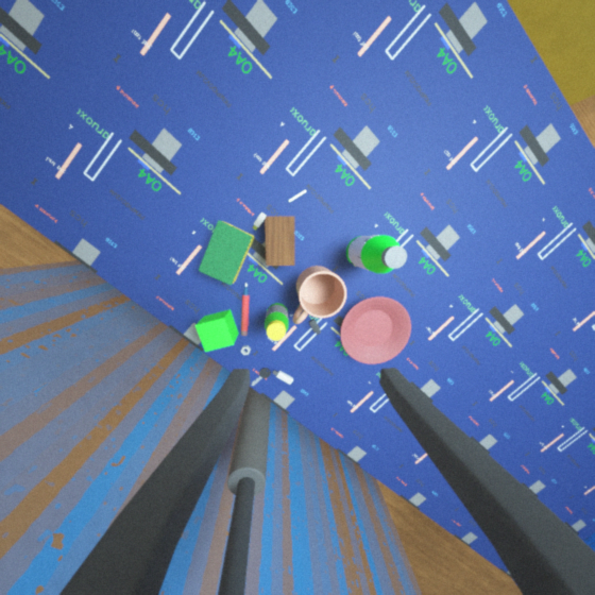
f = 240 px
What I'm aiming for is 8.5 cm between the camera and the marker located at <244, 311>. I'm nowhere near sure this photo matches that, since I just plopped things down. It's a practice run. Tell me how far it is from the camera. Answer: 46.4 cm
